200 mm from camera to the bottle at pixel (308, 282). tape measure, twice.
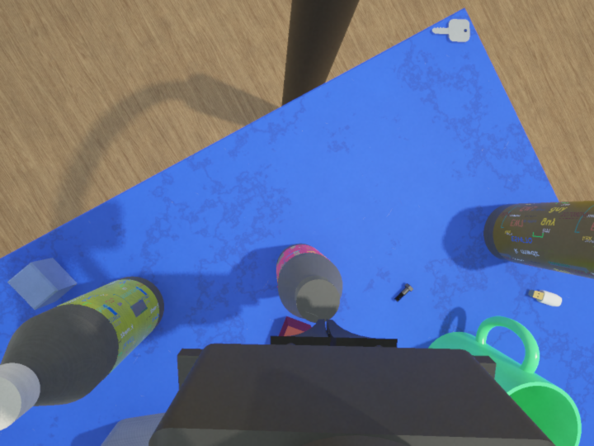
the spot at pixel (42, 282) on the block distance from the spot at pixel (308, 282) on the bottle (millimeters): 253
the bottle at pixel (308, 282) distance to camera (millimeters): 200
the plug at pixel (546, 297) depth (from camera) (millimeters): 341
